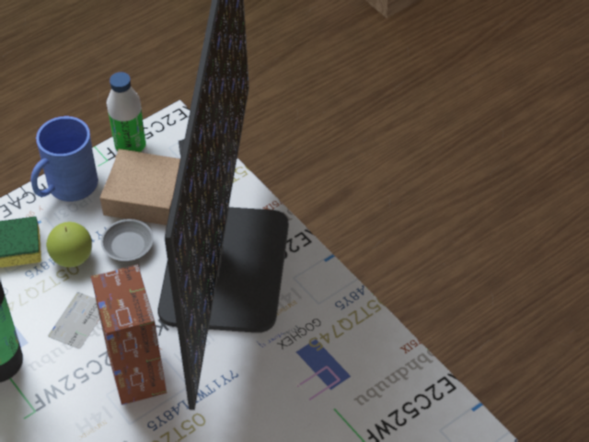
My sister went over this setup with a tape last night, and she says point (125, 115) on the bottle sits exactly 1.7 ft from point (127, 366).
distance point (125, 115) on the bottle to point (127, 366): 1.7 ft
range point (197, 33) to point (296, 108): 1.3 ft
